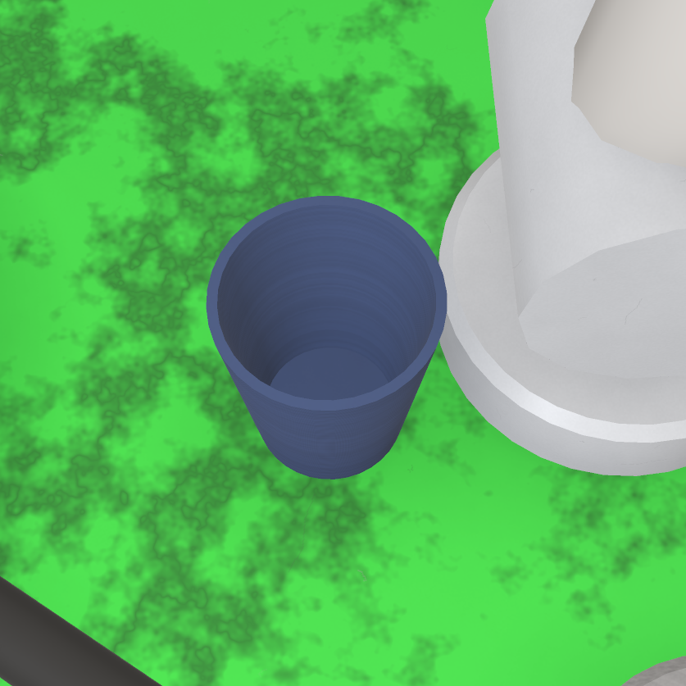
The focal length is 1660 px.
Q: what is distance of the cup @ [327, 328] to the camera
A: 0.515 m
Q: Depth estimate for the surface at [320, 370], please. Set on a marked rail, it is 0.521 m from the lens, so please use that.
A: 0.521 m
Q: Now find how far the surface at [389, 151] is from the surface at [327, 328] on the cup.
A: 0.078 m
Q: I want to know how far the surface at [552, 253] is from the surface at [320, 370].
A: 0.132 m
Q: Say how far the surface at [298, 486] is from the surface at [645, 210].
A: 0.163 m
